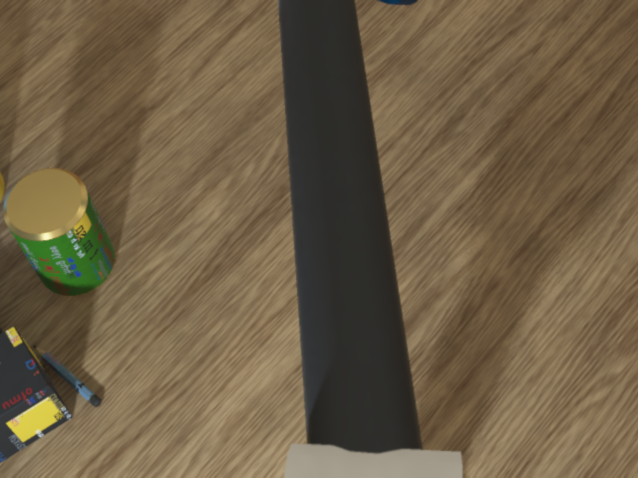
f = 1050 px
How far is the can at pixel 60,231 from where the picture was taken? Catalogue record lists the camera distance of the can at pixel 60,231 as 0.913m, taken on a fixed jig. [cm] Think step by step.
Depth ~ 91.3 cm (as stated)
There's nothing to calculate: the depth is 91.3 cm.
